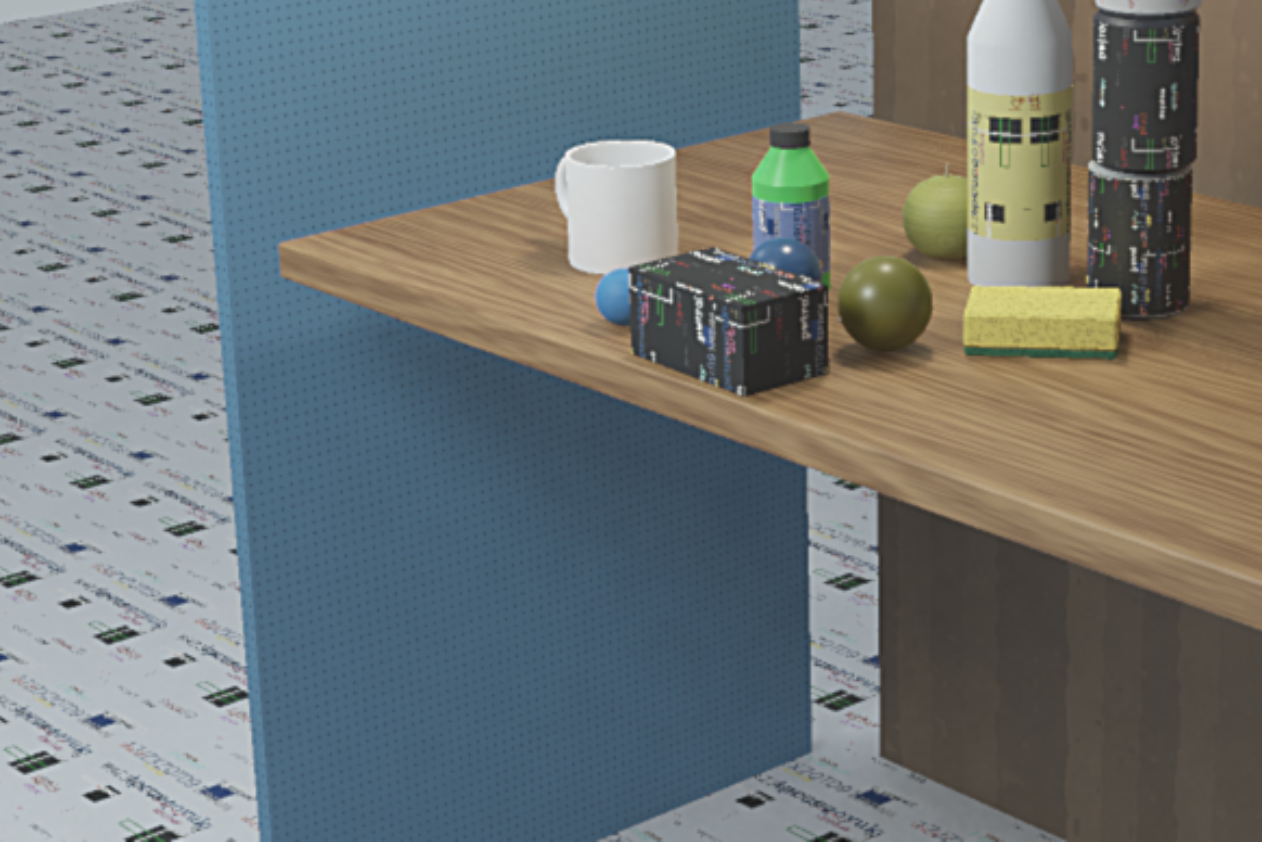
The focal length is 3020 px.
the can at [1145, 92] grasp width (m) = 0.07
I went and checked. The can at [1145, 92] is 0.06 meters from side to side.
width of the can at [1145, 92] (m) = 0.06
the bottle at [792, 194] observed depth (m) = 1.84
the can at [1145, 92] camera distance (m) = 1.74
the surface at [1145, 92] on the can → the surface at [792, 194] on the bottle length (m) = 0.23
